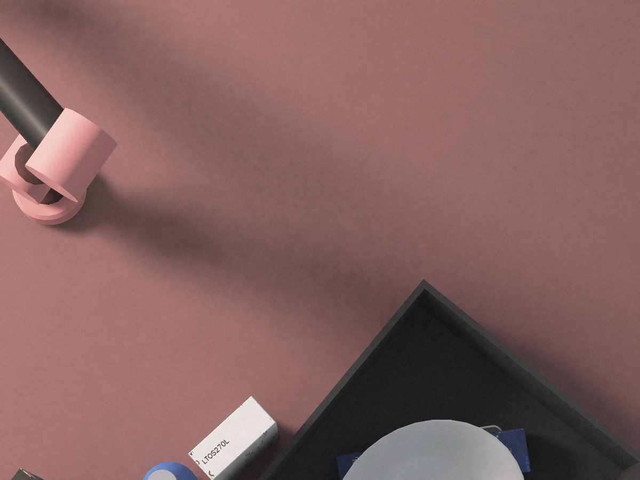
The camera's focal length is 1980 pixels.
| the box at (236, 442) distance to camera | 2 meters |
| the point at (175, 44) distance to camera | 2.3 meters |
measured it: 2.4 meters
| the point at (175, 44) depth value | 2.4 meters |
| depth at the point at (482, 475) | 2.2 meters |
